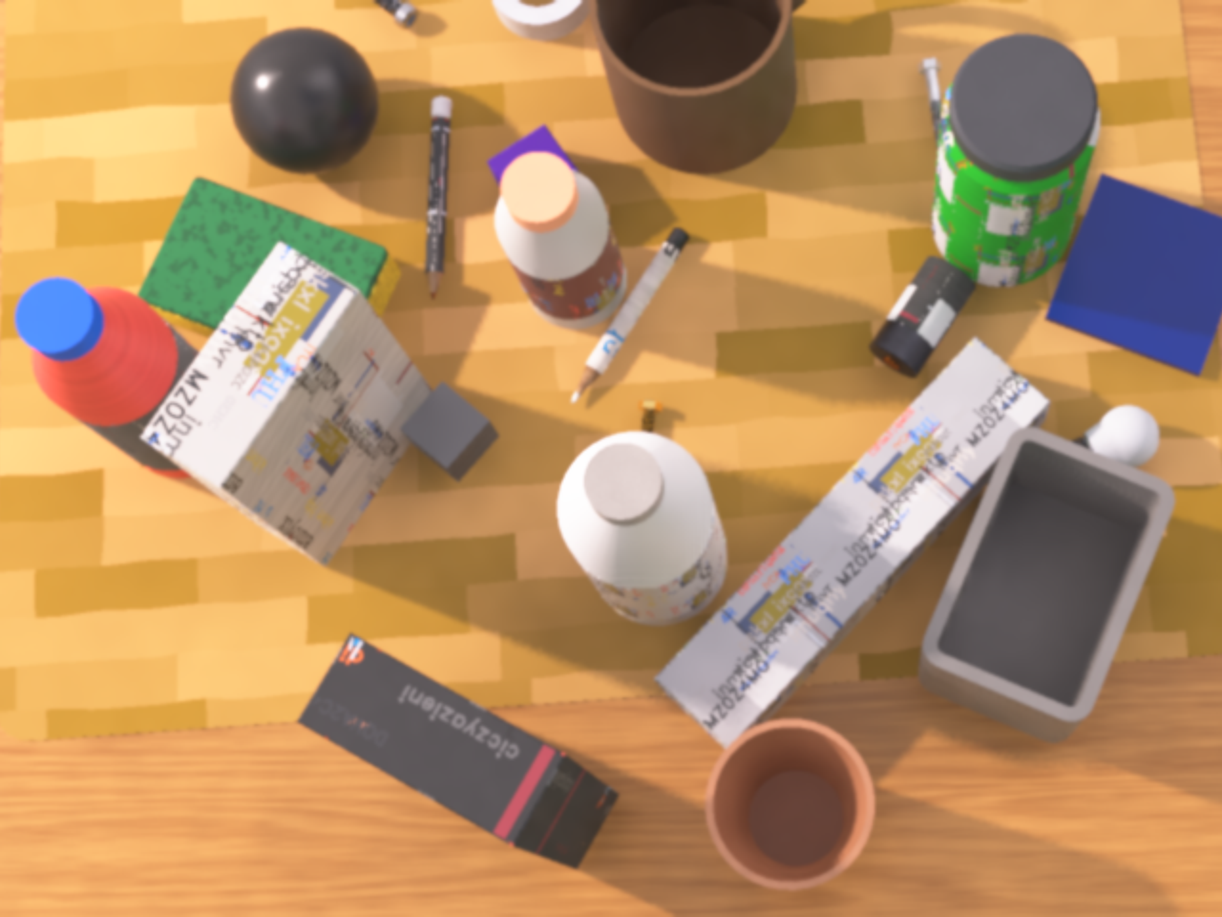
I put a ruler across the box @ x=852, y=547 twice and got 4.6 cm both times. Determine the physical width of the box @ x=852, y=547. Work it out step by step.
Real size = 4.6 cm (as stated)
So the width is 4.6 cm.
